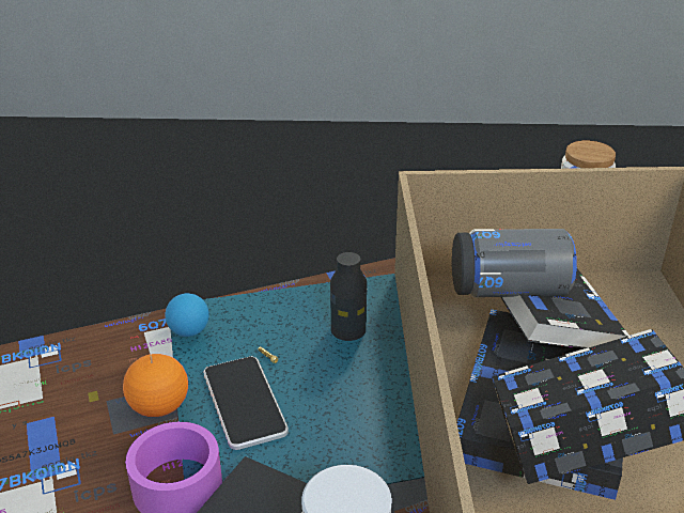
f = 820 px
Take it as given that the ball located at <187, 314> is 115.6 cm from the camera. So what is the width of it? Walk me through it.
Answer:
Depth ~ 115.6 cm (given)
Endpoints: (172, 330), (203, 299)
Size in the image = sqrt((203 - 172)**2 + (330 - 299)**2) = 44 px
Actual size = depth * size in the image / focal length = 115.6 * 44 / 820 = 6.2 cm
